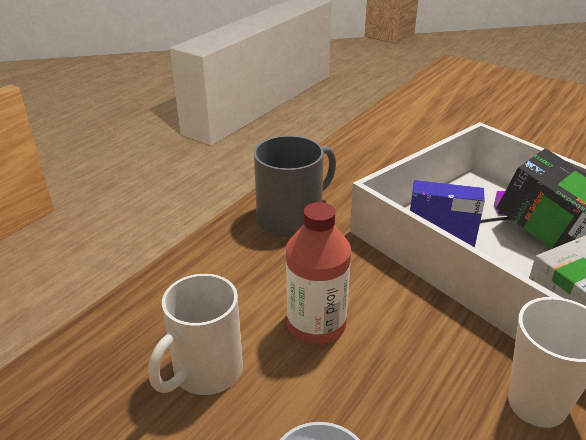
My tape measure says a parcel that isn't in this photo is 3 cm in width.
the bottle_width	6 cm
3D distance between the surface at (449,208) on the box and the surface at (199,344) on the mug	34 cm
